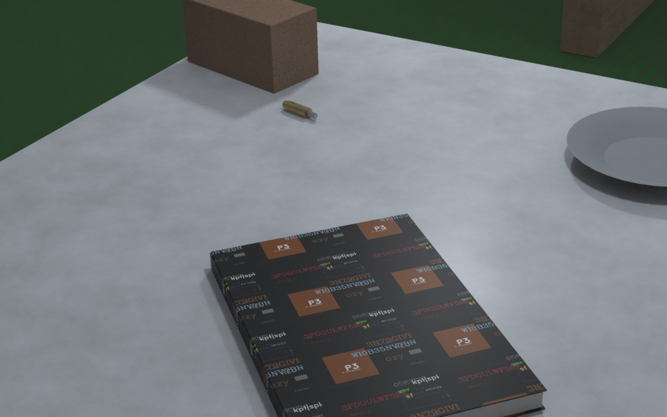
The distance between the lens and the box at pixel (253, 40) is 1194 millimeters.
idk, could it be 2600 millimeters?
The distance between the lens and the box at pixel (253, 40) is 1194 millimeters.
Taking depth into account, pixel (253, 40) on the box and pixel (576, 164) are 364 millimeters apart.
